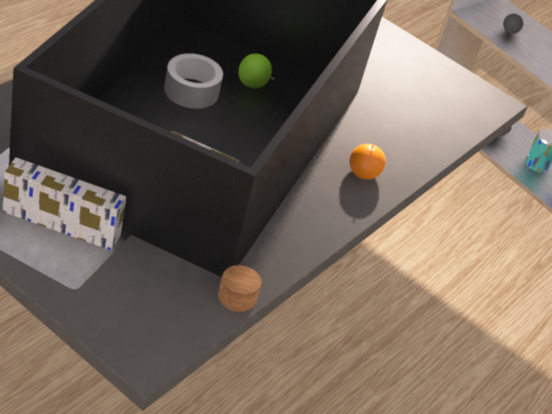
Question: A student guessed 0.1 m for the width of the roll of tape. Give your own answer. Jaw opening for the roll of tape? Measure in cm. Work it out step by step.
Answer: Depth ≈ 195.3 cm
Opposite edges: (166, 76), (220, 85)
Size in the image = √((220 − 166)² + (85 − 76)²) = 55 px
Focal length ≈ 1080 px
Physical size = depth × size in the image ÷ focal length = 195.3 × 55 ÷ 1080 = 9.9 cm
